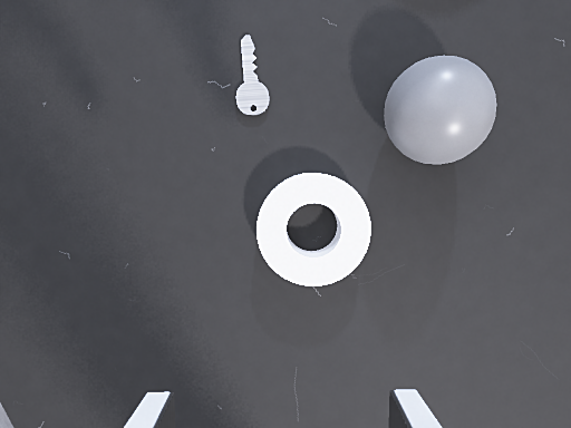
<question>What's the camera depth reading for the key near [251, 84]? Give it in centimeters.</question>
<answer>24.5 cm.</answer>
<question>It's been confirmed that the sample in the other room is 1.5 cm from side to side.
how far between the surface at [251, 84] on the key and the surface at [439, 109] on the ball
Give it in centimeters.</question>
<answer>11 cm.</answer>
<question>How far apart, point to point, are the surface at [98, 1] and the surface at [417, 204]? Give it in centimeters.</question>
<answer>22.7 cm.</answer>
